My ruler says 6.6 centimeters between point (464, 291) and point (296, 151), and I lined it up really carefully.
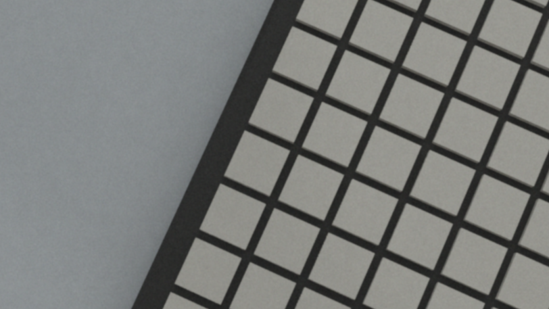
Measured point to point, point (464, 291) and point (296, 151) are 6.6 centimeters apart.
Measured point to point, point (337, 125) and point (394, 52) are 2.9 centimeters apart.
